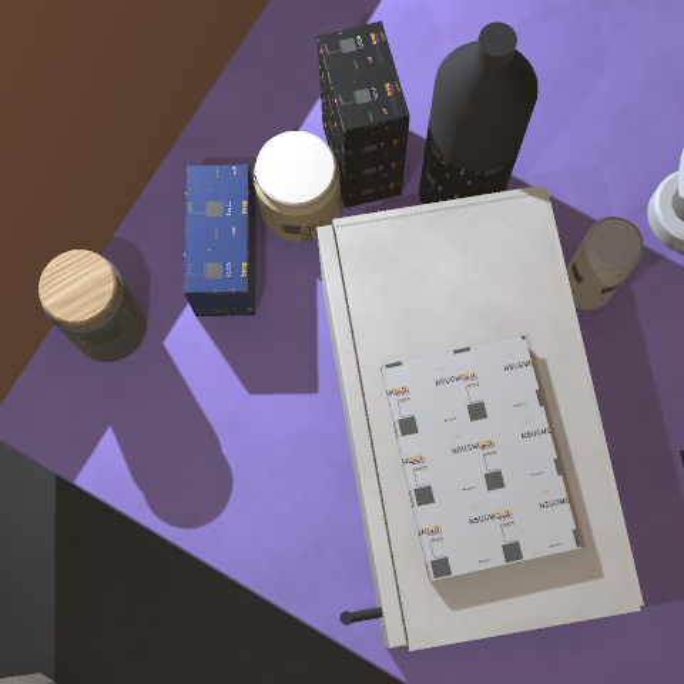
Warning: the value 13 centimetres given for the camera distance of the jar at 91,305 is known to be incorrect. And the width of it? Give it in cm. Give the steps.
Depth ~ 100.7 cm
Edges: (64, 334), (122, 276)
Size in the image = sqrt((122 - 64)**2 + (334 - 276)**2) = 82 px
Focal length ~ 1110 px
Real size = depth * size in the image / focal length = 100.7 * 82 / 1110 = 7.4 cm
